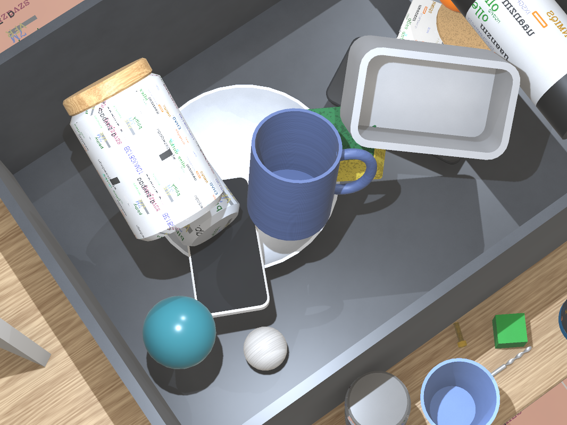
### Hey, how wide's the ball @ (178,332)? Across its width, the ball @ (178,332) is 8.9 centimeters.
8.9 centimeters.

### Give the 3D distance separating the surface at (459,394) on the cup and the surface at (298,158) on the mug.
About 38.6 centimeters.

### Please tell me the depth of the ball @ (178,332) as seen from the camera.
About 147.7 centimeters.

